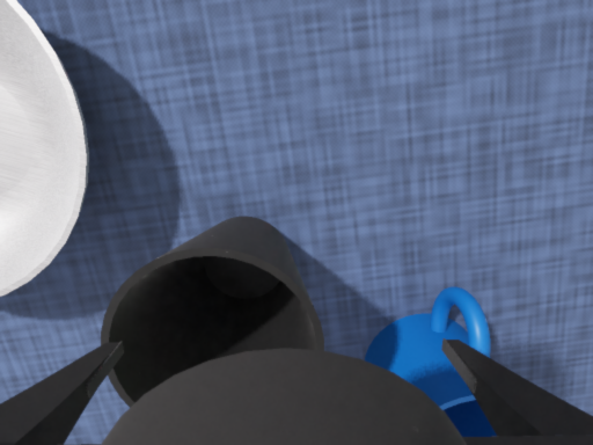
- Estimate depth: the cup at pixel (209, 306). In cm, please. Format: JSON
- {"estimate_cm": 20.5}
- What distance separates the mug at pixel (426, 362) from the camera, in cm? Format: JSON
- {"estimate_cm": 19.2}
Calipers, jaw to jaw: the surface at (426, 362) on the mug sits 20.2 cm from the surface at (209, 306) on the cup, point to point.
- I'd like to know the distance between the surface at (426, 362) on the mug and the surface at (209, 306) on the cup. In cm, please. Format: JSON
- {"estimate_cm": 20.2}
